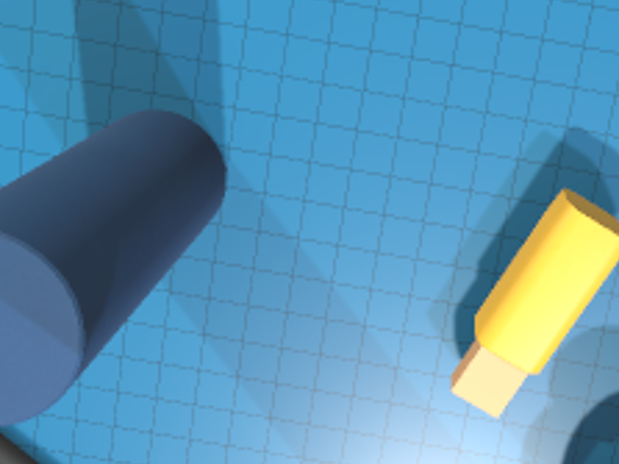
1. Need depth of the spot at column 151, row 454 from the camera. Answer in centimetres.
26.9
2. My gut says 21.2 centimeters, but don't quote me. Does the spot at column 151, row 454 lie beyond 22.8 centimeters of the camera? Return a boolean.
true
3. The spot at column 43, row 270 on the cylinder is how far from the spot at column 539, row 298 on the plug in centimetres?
11.4
